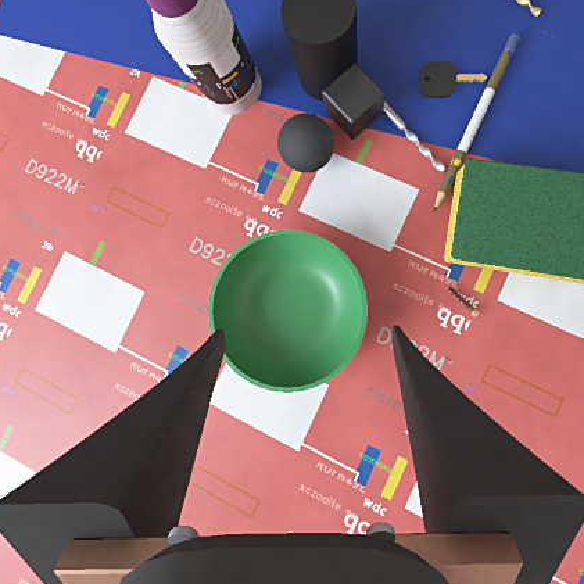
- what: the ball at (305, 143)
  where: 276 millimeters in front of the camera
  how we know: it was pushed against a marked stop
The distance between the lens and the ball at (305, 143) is 276 millimeters.
